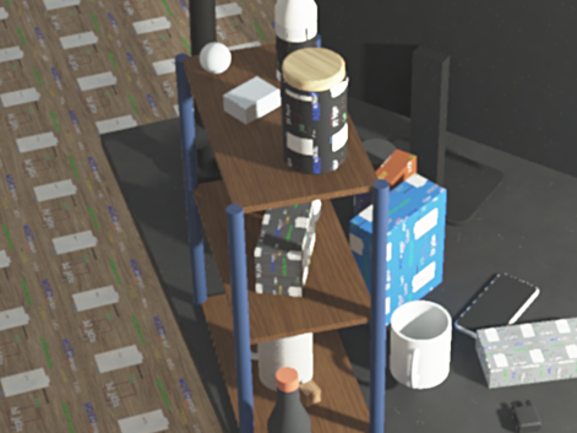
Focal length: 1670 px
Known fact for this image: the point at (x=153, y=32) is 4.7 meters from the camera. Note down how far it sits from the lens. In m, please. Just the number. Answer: 4.7
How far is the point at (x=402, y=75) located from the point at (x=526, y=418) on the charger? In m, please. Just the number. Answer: 0.66
